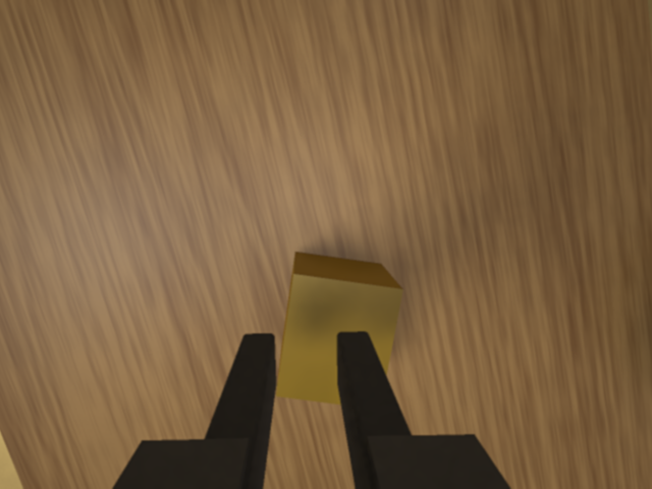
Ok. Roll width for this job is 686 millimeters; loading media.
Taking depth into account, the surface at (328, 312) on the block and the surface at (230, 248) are 74 millimeters apart.
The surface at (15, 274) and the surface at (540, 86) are 296 millimeters apart.
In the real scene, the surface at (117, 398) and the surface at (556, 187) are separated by 271 millimeters, point to point.
